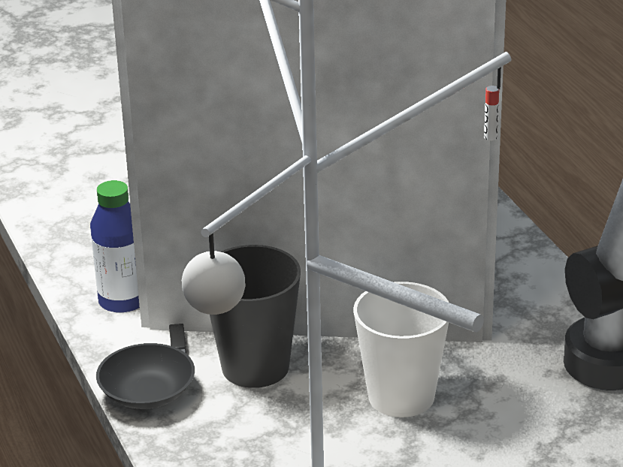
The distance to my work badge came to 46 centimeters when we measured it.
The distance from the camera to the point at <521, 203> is 364 centimeters.
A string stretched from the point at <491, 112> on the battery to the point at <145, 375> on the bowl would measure 48 centimeters.
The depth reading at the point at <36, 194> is 202 centimeters.
